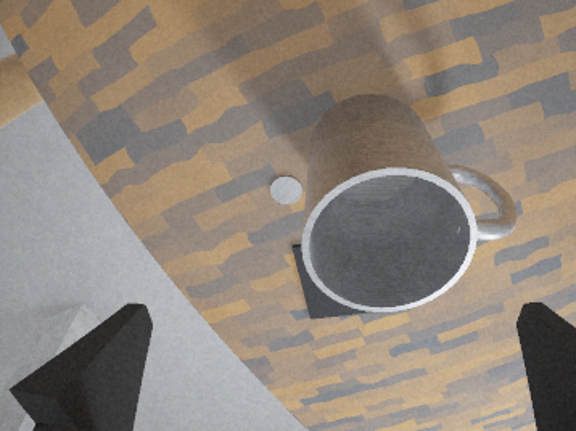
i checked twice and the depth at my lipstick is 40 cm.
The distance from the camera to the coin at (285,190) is 28 cm.
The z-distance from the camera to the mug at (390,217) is 25 cm.
